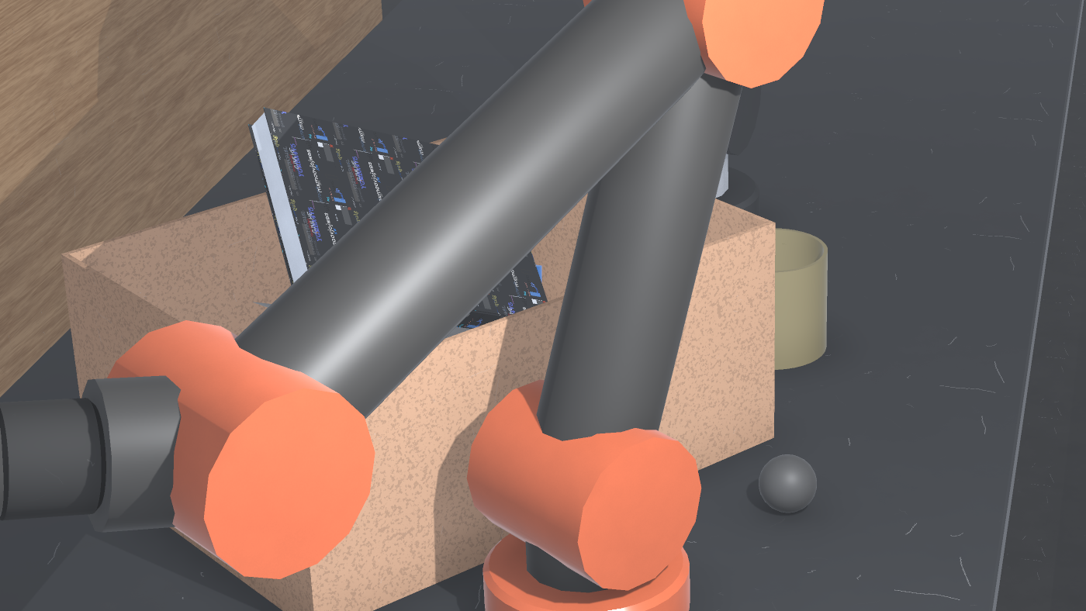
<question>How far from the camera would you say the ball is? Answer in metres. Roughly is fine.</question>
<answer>1.6</answer>
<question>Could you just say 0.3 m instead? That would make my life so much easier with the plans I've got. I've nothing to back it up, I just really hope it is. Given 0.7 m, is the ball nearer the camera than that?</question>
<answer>No.</answer>
